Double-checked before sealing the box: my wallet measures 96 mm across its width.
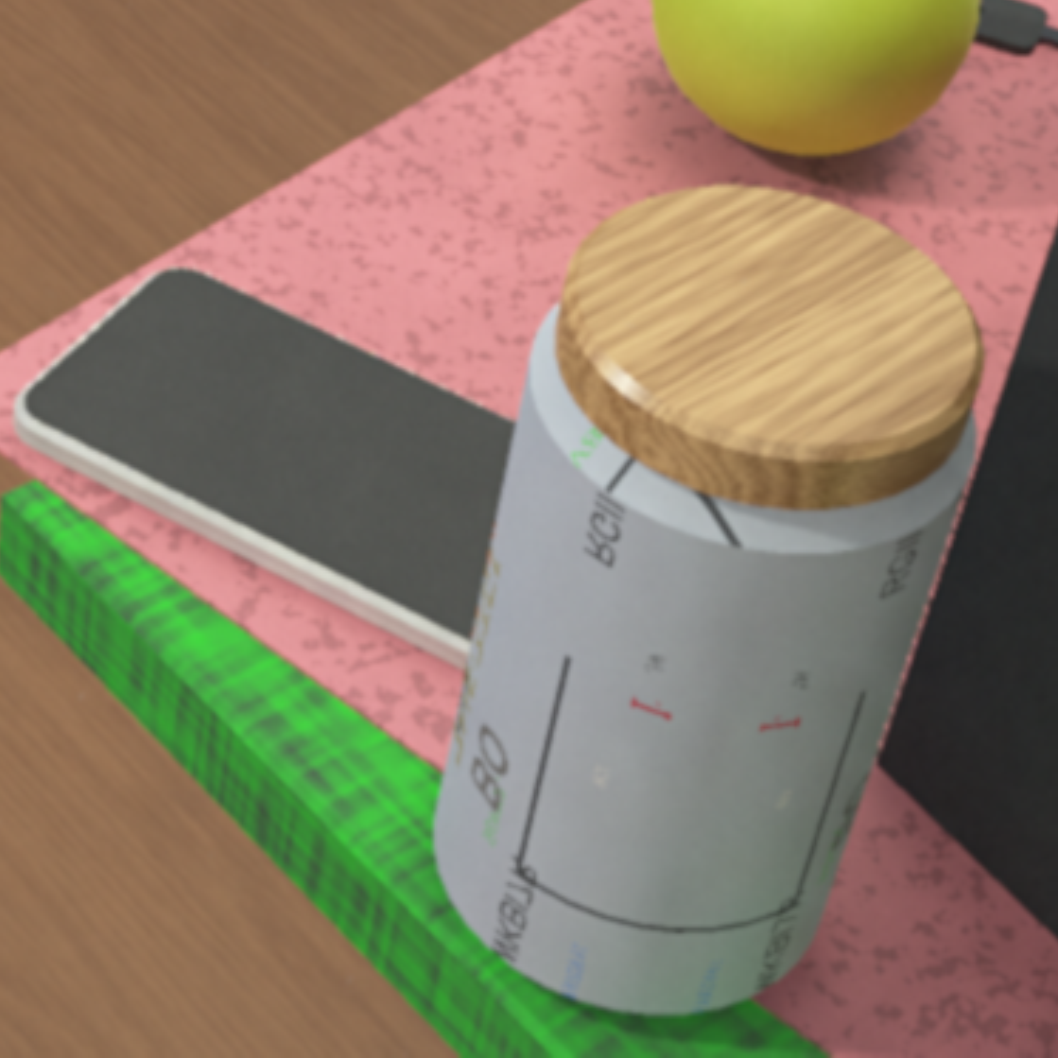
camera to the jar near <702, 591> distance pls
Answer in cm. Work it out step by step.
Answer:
Physical span: about 7.7 cm
Edge pixels: (495, 531), (904, 668)
Span in pixels = sqrt((904 - 495)^2 + (668 - 531)^2) = 431 px
Focal length: about 3220 px
Distance = focal length * physical span / span in pixels = 3220 * 7.7 / 431 = 57.5 cm
